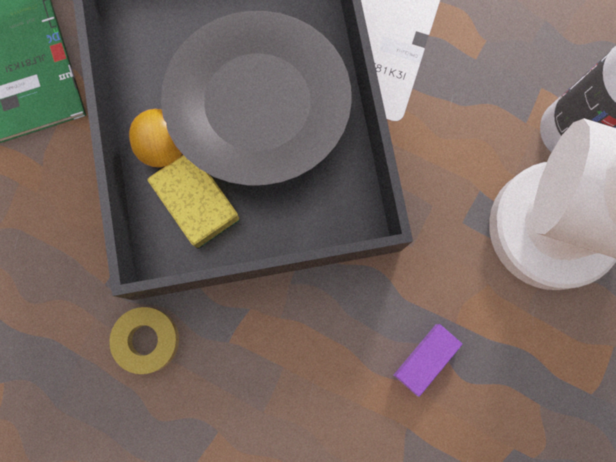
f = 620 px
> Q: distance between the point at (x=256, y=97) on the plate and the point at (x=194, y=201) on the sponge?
13 centimeters
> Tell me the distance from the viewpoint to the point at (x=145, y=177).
69.8 centimeters
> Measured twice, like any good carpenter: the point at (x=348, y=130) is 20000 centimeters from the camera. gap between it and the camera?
I think there's been a mix-up: it looks like 71.1 centimeters, not 20000 centimeters.
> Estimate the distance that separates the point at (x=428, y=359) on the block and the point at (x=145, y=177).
36.9 centimeters
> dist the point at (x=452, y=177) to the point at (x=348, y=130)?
13 centimeters
